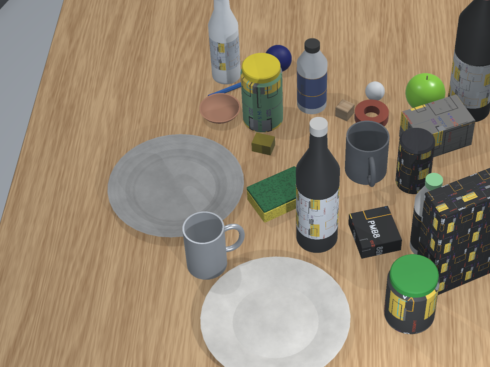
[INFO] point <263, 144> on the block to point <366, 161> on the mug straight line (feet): 0.7
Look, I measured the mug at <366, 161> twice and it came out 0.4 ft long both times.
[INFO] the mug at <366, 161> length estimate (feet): 0.4
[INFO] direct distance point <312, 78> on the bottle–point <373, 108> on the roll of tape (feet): 0.5
